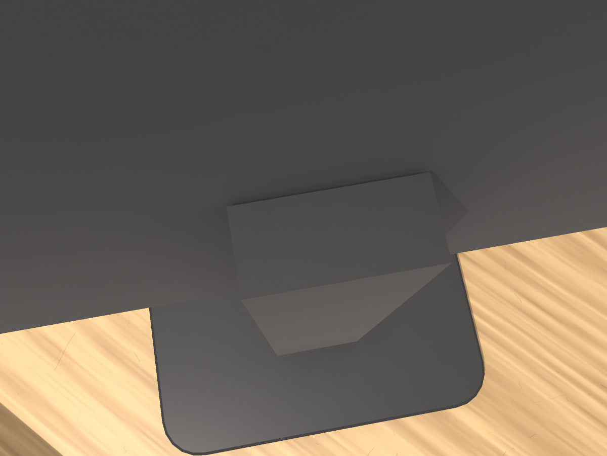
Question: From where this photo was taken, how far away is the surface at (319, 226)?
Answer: approximately 160 millimeters

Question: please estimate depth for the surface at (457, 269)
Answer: approximately 432 millimeters

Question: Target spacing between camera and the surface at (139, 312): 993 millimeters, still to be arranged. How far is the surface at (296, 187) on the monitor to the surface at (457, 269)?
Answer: approximately 295 millimeters

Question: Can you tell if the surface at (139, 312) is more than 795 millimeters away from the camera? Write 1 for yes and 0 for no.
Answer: 0

